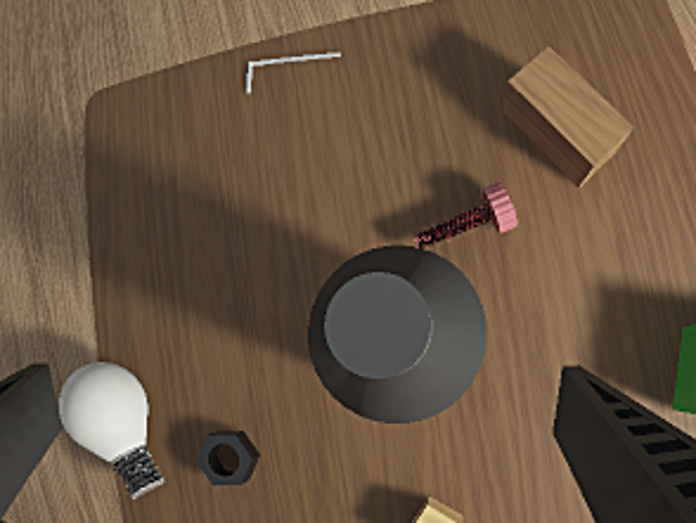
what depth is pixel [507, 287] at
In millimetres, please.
357
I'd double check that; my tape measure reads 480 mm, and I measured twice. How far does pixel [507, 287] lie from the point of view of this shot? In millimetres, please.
480
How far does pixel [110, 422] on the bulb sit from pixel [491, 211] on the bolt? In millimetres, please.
345
